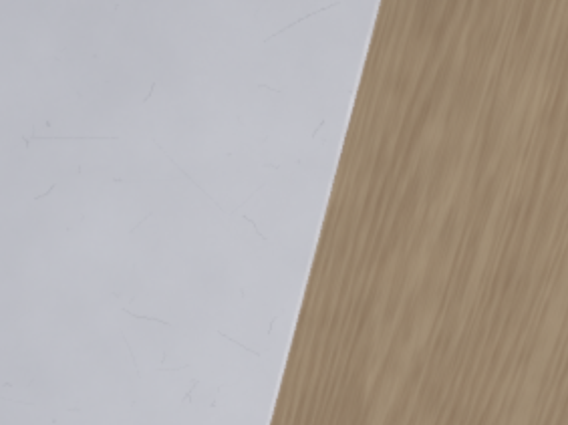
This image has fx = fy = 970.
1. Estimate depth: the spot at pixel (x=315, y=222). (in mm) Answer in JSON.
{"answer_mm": 392}
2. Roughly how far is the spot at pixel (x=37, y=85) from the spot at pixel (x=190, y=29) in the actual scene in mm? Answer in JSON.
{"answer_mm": 61}
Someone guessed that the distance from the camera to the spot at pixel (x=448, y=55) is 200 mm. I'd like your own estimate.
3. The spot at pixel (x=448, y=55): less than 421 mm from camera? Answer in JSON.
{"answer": false}
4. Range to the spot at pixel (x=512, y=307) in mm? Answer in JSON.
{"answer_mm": 1182}
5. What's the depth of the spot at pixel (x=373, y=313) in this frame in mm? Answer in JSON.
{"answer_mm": 1162}
